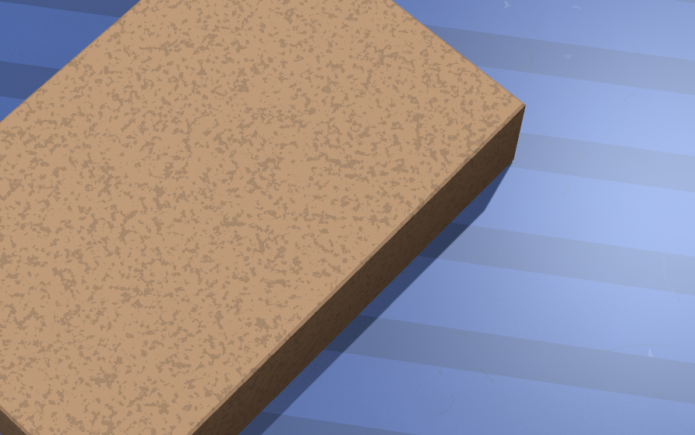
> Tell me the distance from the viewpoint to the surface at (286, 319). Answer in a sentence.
I'd estimate 479 mm.
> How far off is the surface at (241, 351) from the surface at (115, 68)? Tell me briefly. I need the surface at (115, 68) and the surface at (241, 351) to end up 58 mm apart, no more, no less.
93 mm or so.
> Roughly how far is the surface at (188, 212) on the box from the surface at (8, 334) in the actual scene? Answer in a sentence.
They're about 58 mm apart.
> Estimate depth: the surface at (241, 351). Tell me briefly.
Maybe 475 mm.
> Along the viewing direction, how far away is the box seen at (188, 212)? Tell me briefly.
Looks like 492 mm.
